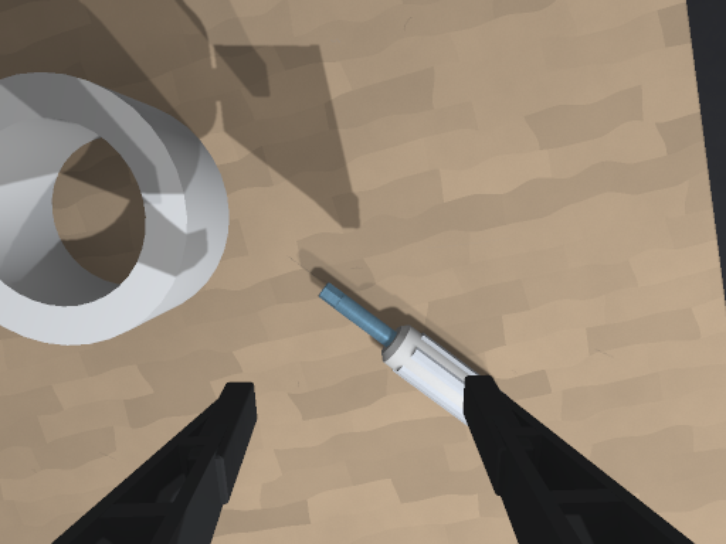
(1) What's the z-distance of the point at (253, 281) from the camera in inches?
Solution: Around 9.1 inches
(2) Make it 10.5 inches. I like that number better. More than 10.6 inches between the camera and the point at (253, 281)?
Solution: No
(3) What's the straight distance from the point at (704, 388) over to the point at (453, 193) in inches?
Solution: Around 6.4 inches
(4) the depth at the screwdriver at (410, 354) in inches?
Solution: Around 8.2 inches
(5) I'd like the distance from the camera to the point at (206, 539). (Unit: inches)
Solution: Around 3.6 inches
